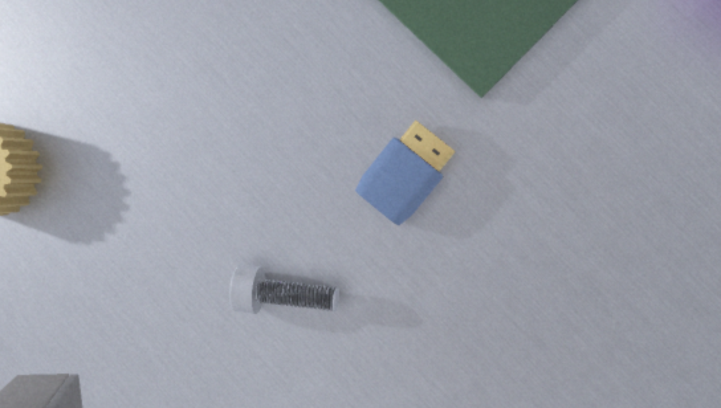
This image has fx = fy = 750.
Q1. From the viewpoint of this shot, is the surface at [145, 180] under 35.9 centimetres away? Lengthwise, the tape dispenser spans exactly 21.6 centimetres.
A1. yes

